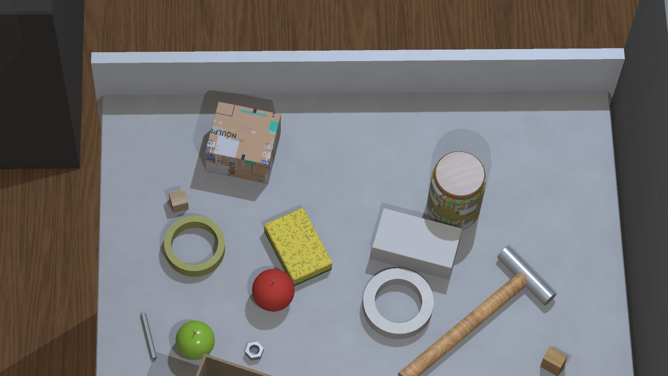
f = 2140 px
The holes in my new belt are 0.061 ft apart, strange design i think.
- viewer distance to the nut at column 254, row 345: 11 ft.
